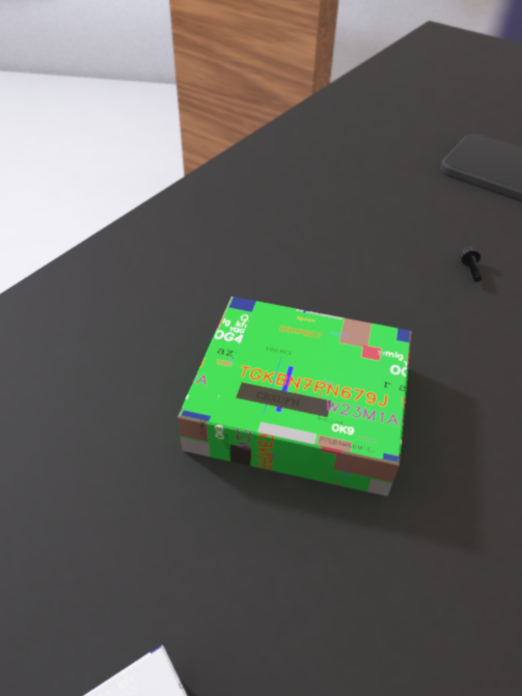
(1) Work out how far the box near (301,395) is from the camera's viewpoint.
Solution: Depth: 23.2 cm.
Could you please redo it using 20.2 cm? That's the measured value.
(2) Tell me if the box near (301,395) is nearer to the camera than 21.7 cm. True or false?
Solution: True
